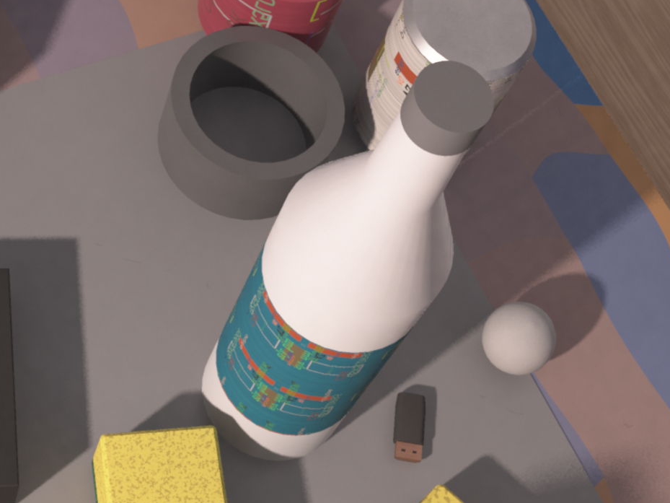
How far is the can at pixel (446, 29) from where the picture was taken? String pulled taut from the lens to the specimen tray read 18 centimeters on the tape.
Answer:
80.9 centimeters
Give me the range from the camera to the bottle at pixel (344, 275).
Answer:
62.5 centimeters
